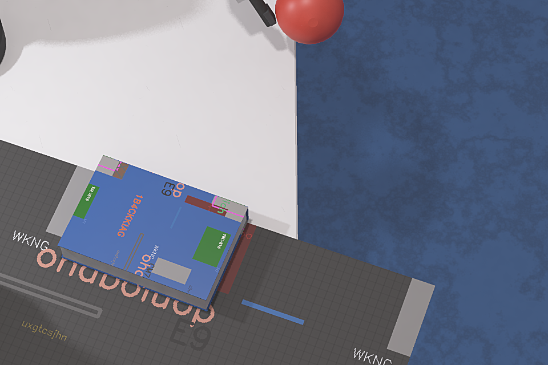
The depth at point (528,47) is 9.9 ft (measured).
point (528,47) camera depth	9.9 ft
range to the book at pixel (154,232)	6.1 ft
